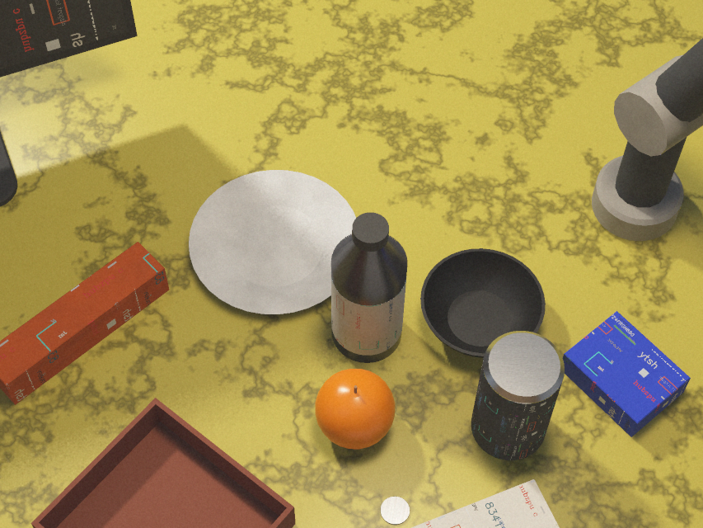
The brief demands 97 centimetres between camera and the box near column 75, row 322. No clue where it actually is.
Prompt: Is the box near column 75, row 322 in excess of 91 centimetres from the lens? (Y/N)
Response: Y

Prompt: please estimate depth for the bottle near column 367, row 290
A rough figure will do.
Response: 110 centimetres

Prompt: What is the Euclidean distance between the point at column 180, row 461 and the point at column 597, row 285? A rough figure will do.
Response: 42 centimetres

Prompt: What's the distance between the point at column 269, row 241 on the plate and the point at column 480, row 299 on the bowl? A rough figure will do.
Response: 21 centimetres

